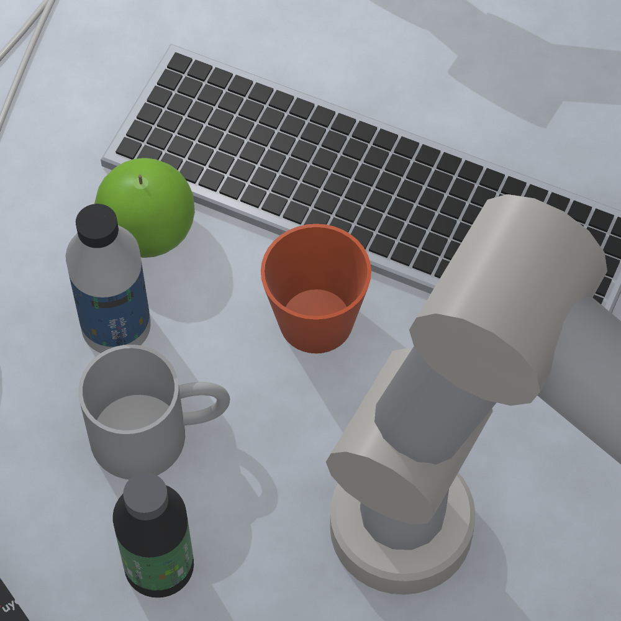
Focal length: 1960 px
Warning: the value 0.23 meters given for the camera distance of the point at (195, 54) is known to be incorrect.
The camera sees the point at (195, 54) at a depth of 1.67 meters.
